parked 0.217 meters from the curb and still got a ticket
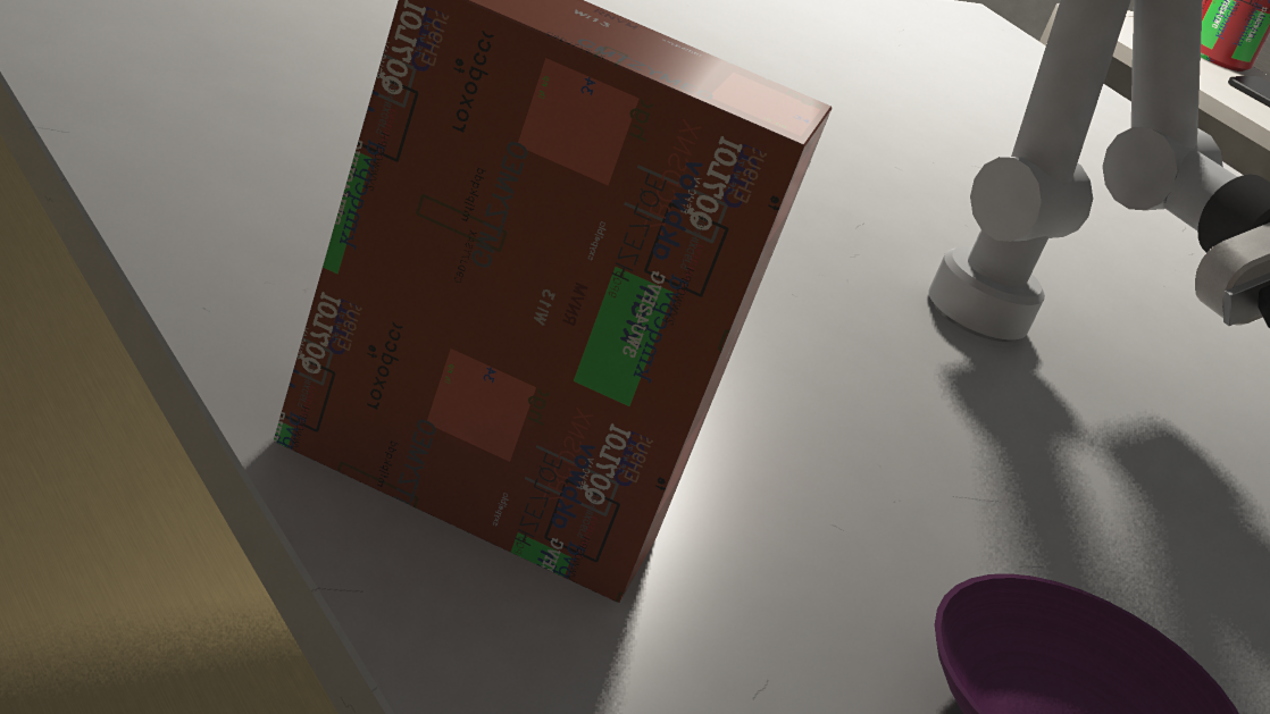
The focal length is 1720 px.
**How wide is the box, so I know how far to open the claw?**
approx. 0.172 meters

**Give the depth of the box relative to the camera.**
approx. 0.697 meters

